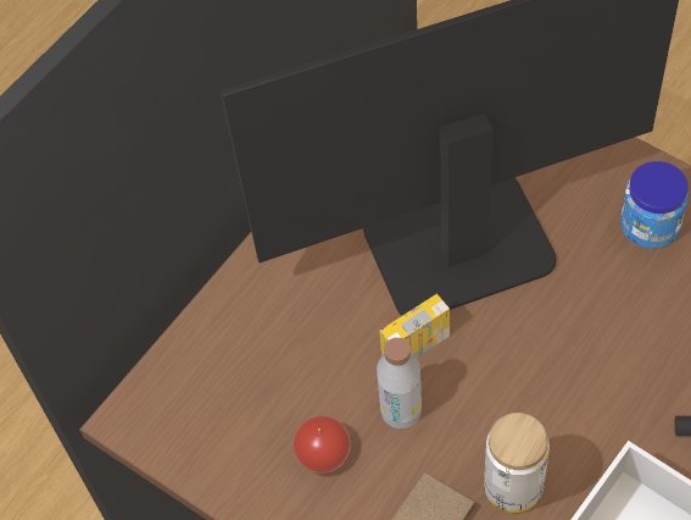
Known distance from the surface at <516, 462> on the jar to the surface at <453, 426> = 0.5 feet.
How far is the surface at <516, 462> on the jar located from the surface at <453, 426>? 0.5 feet.
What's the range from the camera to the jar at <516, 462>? 4.2 feet.
